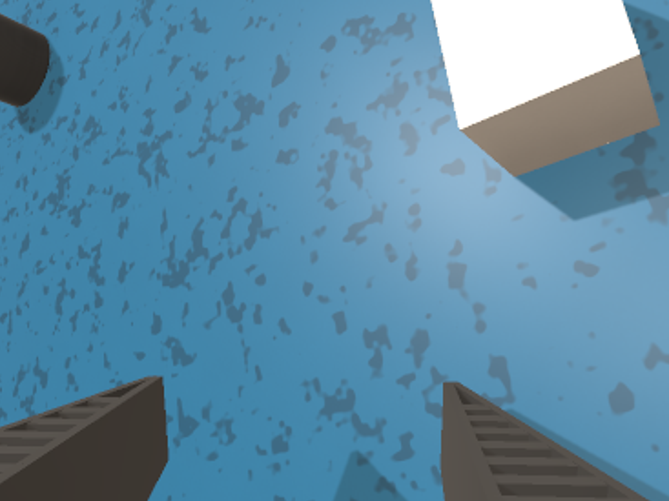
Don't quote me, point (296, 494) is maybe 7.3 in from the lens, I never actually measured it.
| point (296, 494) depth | 5.4 in. |
